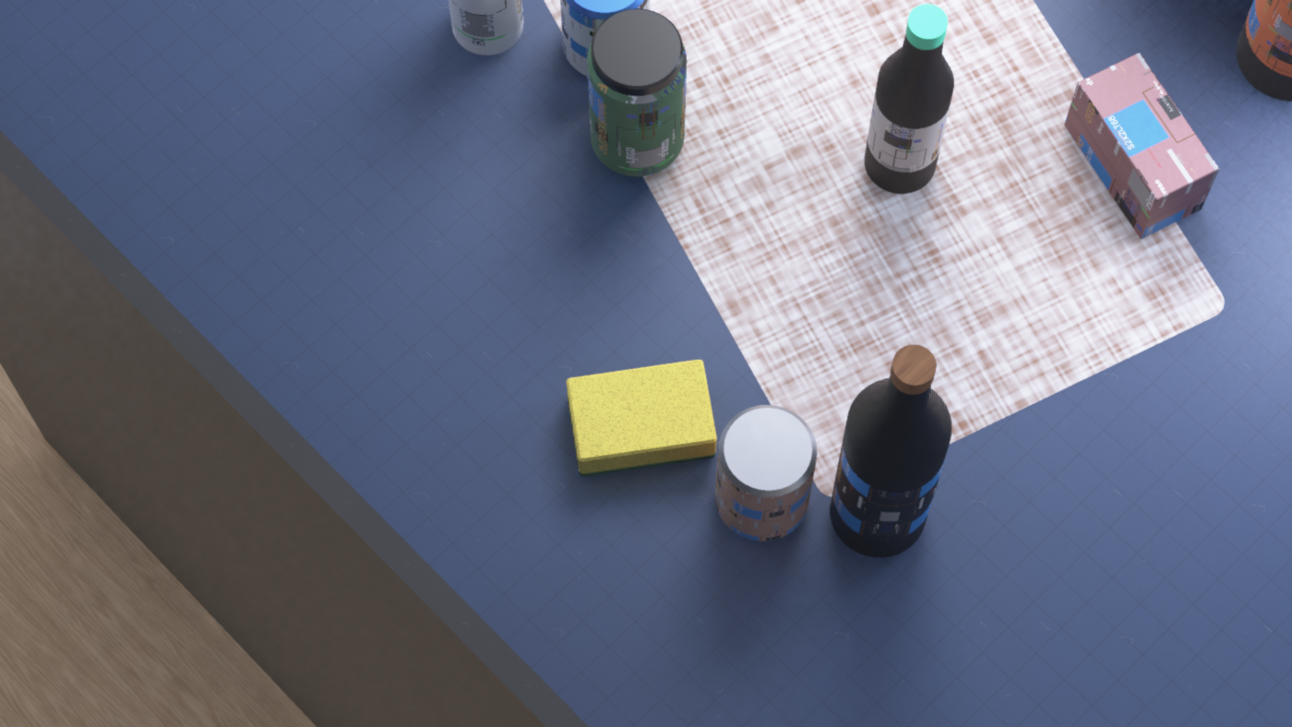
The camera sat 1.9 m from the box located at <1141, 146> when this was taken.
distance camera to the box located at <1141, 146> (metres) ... 1.9
